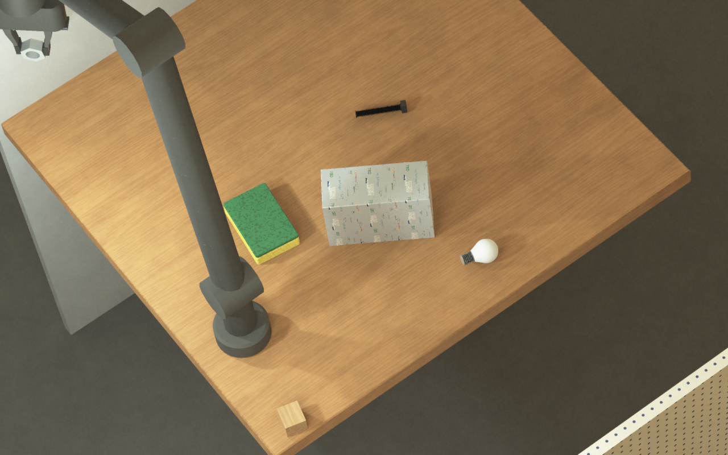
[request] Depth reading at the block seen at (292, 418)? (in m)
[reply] 3.78
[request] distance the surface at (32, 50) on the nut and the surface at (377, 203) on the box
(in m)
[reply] 0.55
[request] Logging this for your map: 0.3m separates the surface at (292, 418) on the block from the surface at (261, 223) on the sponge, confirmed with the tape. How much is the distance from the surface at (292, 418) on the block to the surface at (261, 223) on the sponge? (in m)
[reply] 0.3
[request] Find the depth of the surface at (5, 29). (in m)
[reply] 3.54
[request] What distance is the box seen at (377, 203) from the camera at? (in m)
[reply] 3.52
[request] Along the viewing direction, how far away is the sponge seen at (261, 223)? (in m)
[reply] 3.61
